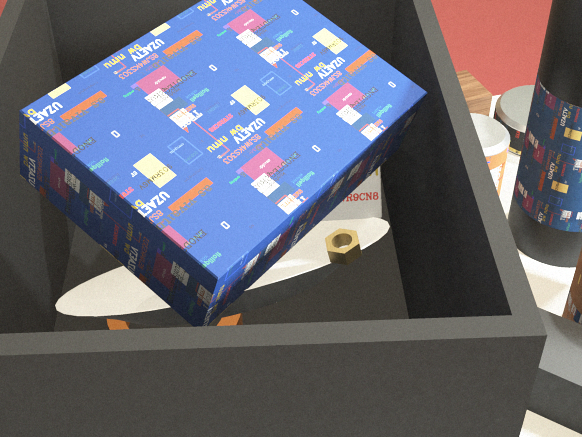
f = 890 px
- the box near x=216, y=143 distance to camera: 19 inches
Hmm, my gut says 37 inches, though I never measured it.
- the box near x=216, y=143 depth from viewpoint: 19 inches
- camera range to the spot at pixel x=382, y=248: 30 inches
